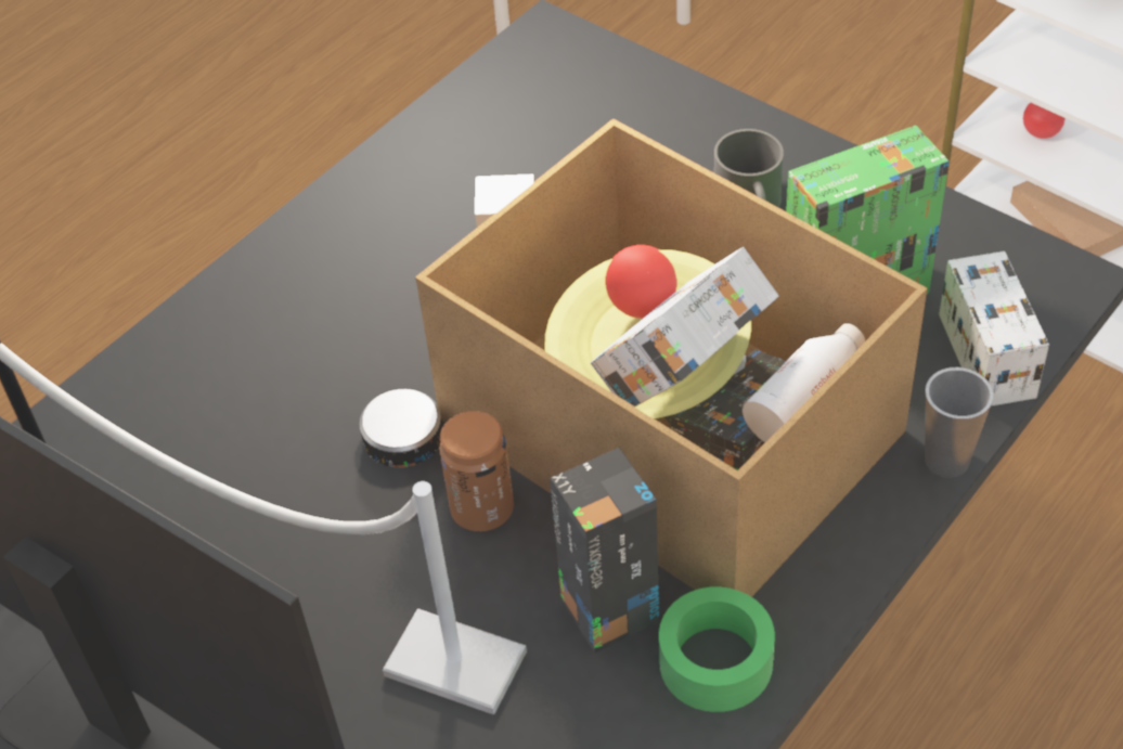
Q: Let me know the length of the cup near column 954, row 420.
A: The span of the cup near column 954, row 420 along its longest direction is 0.4 feet.
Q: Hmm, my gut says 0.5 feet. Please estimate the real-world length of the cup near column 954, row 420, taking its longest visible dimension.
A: The overall length of the cup near column 954, row 420 works out to 0.4 feet.
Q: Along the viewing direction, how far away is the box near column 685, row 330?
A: The distance between the lens and the box near column 685, row 330 is 5.3 feet.
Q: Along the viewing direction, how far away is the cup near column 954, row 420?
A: The z-distance from the camera to the cup near column 954, row 420 is 5.7 feet.
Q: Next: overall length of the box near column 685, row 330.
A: The true length of the box near column 685, row 330, not its pixel size, is 0.6 feet.
